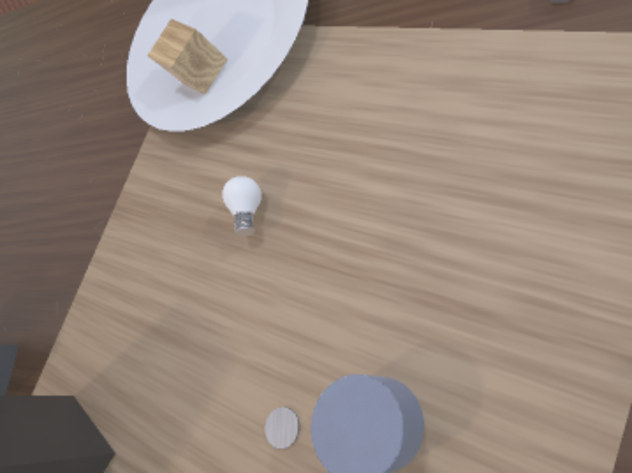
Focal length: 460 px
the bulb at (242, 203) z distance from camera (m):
0.296
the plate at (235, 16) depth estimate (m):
0.381
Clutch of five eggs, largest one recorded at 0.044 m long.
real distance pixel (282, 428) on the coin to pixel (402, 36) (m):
0.246
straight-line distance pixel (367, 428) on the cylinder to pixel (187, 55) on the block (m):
0.279
